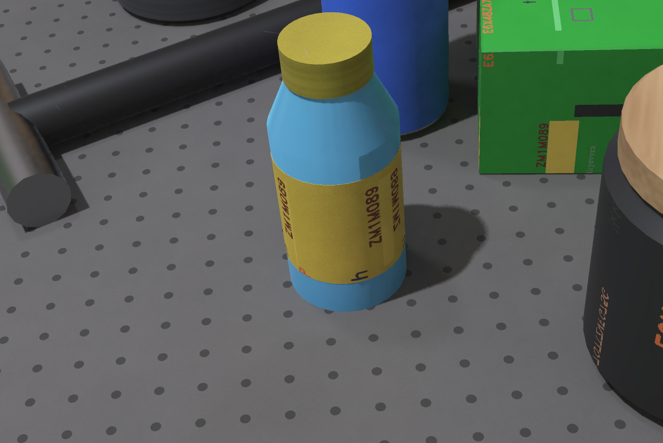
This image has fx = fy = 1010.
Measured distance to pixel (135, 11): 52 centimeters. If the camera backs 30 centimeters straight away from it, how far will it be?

Going by the figure you gave, it's 82 centimeters.

